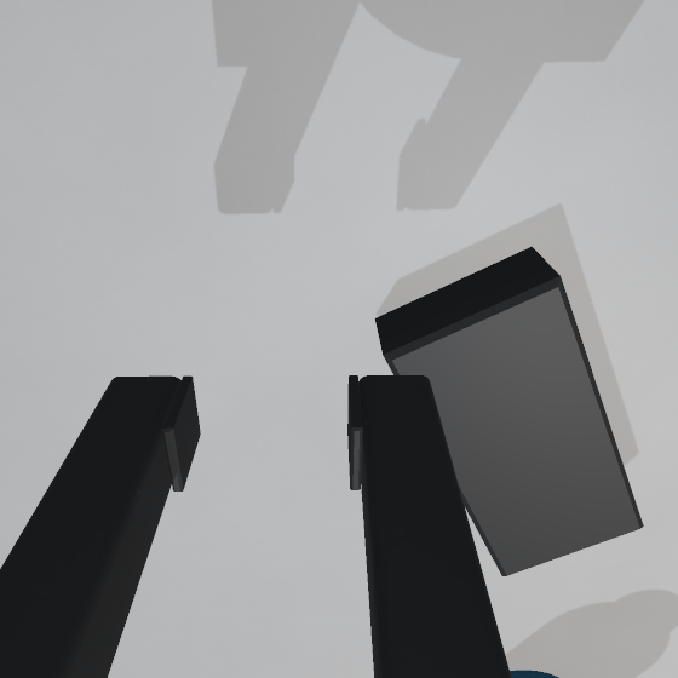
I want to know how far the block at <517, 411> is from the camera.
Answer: It's roughly 13.8 centimeters from the lens.
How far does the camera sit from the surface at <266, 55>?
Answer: 11.8 centimeters.
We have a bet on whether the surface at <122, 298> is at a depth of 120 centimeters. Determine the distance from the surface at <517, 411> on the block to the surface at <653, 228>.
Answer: Close to 5.5 centimeters.
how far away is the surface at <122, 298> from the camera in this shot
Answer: It's 14.3 centimeters away.
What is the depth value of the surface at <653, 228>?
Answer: It's about 14 centimeters away.
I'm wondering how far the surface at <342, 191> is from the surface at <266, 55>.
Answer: Roughly 3.2 centimeters.
